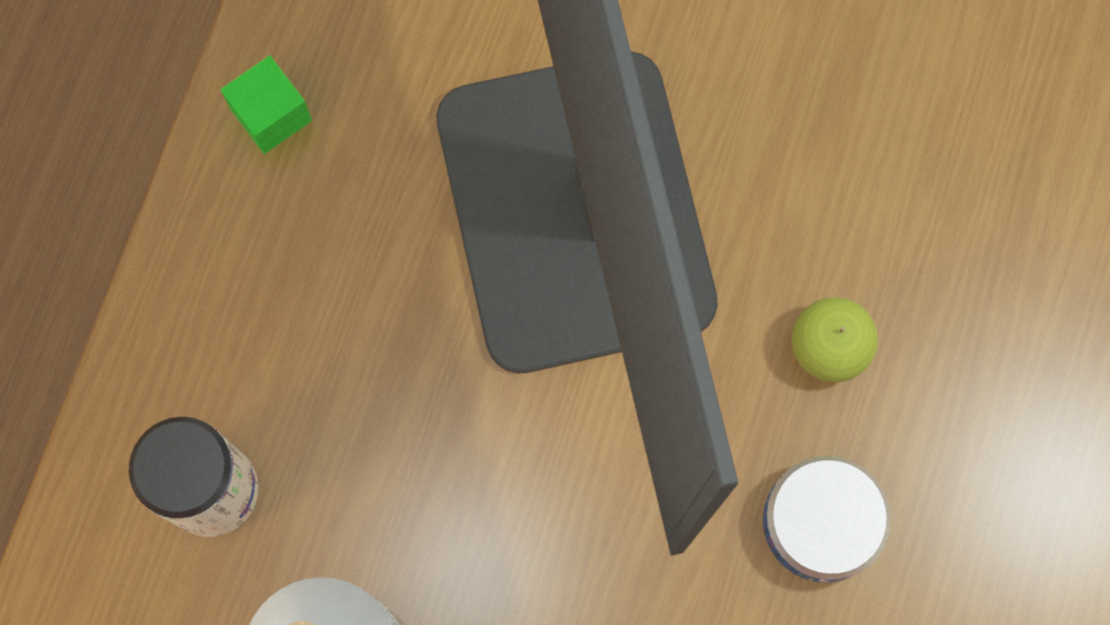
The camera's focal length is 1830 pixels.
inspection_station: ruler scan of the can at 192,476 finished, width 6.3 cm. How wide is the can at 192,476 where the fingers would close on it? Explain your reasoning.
Actual size ≈ 6.3 cm (given)
So the width is 6.3 cm.
